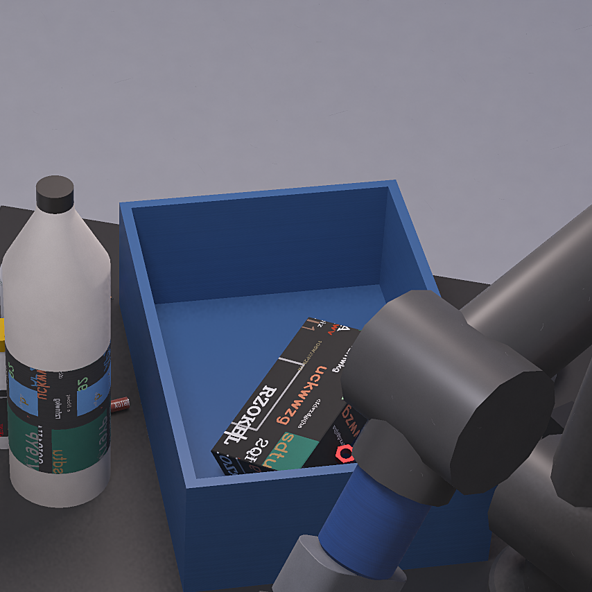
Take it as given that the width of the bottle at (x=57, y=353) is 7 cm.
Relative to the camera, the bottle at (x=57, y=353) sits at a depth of 158 cm.
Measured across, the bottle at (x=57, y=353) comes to 7 cm.
